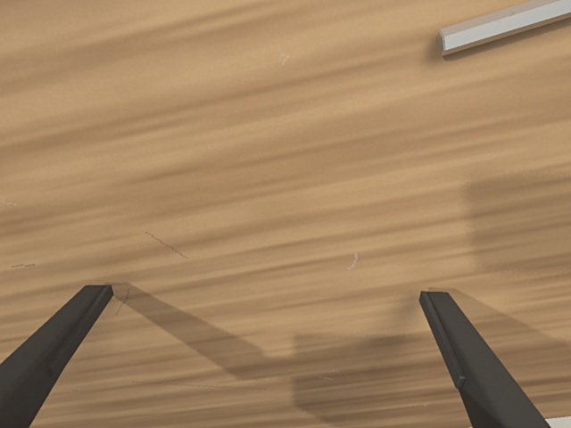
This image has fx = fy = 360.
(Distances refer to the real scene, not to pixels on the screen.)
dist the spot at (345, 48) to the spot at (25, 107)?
About 0.082 m apart.
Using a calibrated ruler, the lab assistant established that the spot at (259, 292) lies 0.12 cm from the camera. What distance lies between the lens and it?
0.12 cm can't be right. It looks like about 0.12 m.
